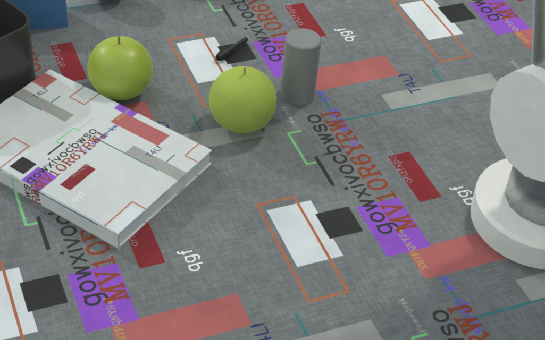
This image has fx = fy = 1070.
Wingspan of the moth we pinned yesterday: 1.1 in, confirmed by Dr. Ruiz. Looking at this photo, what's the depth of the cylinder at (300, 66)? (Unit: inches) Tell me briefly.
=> Estimated at 47.6 in.
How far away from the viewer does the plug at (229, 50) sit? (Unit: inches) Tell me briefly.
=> 51.2 in.
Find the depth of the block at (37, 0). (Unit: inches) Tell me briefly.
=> Somewhere near 51.1 in.
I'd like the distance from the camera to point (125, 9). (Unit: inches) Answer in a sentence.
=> It's about 53.9 in away.
